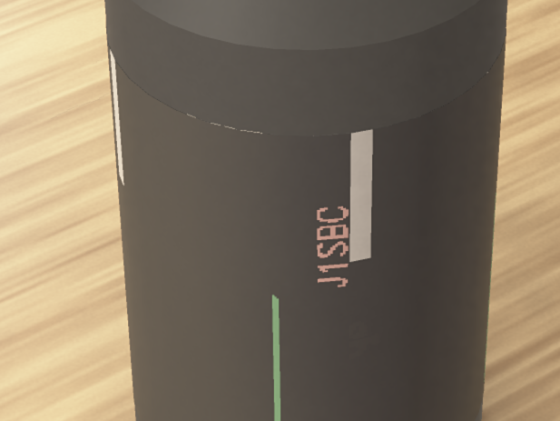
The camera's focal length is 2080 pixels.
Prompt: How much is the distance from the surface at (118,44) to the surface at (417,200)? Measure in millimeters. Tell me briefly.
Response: Estimated: 56 millimeters.

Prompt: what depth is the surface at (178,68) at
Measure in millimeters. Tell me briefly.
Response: Roughly 334 millimeters.

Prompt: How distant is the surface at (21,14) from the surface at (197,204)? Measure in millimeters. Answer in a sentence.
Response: The distance is about 209 millimeters.

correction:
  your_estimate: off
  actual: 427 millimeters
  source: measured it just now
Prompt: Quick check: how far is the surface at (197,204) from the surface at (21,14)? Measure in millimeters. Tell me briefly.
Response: From what you told me, 427 millimeters.

